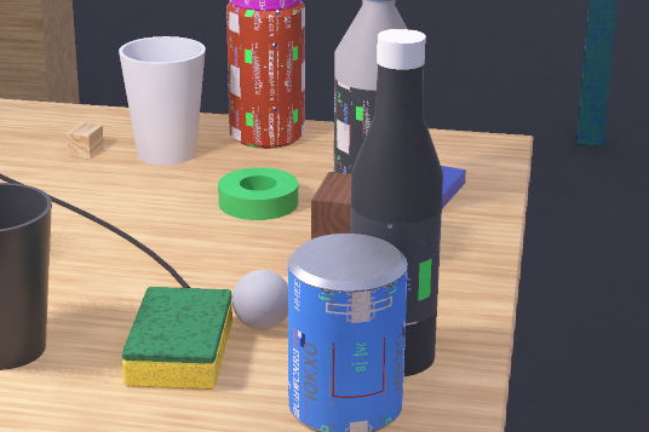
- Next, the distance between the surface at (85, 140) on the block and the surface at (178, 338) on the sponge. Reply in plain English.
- Around 39 centimetres.
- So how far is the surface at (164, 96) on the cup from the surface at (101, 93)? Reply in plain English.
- Roughly 288.6 centimetres.
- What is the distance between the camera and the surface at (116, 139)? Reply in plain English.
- The camera is 131.7 centimetres from the surface at (116, 139).
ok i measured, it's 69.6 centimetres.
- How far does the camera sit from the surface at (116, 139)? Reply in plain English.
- It's 69.6 centimetres, as stated.
